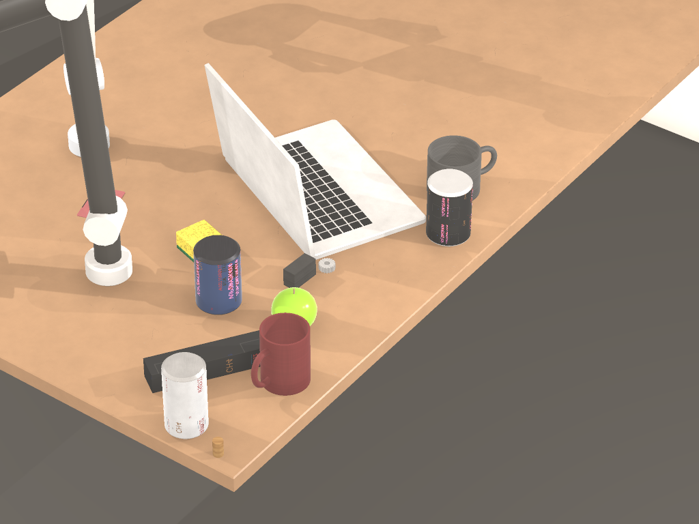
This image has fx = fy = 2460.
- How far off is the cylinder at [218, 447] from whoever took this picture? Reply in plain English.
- I'd say 3.63 metres.
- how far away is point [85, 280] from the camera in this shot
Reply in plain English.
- 3.97 metres from the camera.
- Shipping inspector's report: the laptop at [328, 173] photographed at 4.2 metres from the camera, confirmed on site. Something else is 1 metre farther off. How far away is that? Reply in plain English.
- That comes to 5.2 metres.
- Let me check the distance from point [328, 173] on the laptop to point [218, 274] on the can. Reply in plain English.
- It comes to 0.41 metres.
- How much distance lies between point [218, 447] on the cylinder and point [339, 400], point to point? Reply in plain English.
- It comes to 1.09 metres.
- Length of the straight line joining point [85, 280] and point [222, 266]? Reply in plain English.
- 0.26 metres
